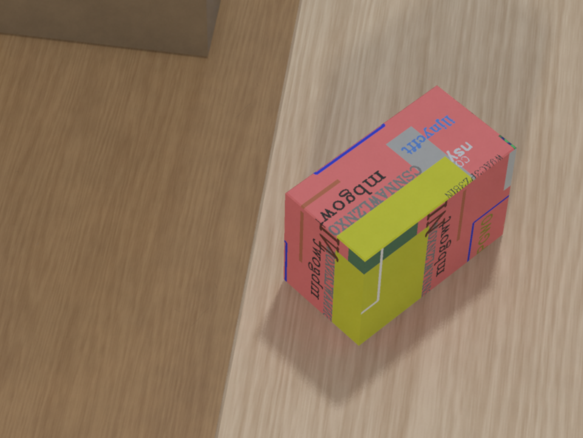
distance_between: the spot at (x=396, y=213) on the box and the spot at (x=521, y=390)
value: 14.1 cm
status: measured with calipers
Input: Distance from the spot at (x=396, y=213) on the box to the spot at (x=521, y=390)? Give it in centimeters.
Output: 14.1 cm
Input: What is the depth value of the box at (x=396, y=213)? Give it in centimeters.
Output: 121.2 cm
